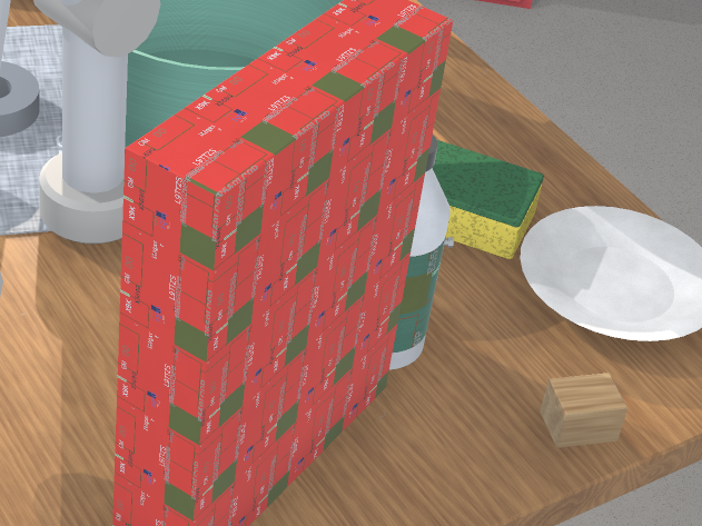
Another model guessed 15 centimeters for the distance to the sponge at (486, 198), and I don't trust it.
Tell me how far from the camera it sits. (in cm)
approximately 111.4 centimeters
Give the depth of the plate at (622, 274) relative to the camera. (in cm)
approximately 111.8 centimeters
